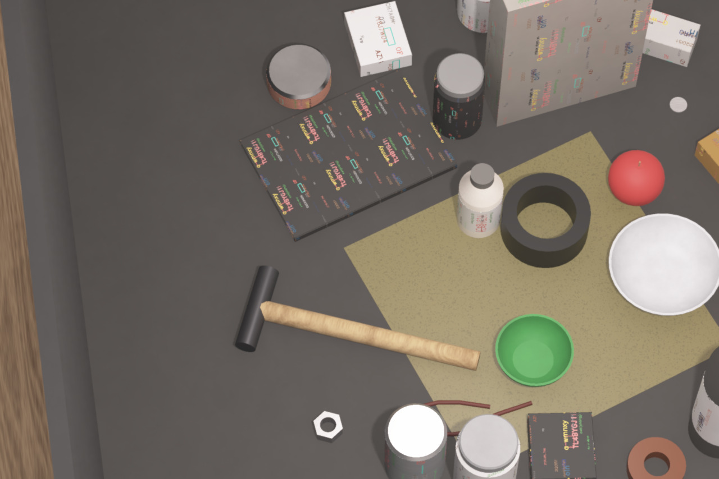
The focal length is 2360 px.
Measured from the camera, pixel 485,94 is 311 centimeters away.
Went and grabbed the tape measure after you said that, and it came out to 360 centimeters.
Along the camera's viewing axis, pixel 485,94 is 360 centimeters out.
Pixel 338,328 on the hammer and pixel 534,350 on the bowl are 29 centimeters apart.
